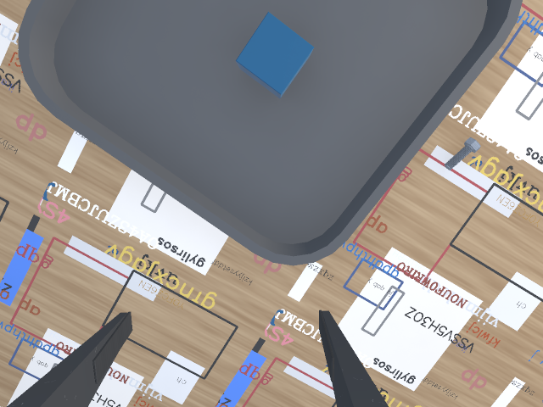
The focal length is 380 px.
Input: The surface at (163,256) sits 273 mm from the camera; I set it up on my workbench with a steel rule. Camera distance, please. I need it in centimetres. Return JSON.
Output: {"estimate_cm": 27.3}
